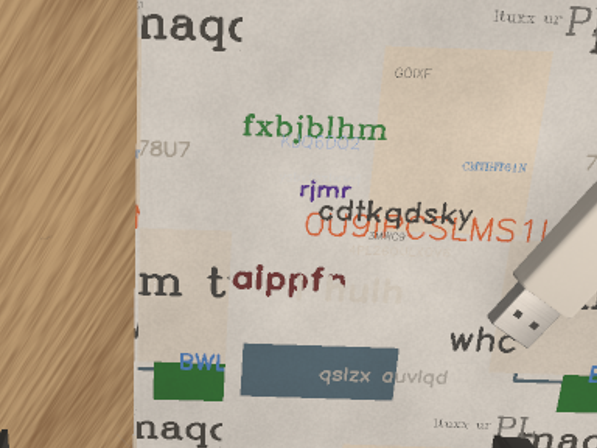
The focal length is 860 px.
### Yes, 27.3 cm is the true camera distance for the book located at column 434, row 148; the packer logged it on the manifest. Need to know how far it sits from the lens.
27.3 cm.

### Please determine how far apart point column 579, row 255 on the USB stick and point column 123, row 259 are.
14.6 cm.

